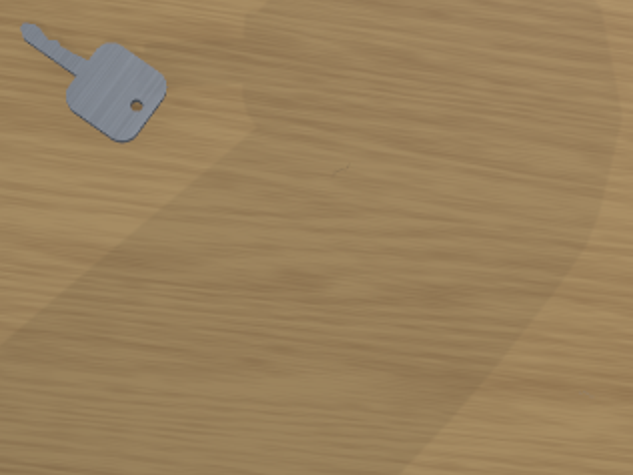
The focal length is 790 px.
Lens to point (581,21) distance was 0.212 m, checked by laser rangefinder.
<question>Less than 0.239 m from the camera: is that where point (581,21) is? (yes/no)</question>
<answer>Yes</answer>
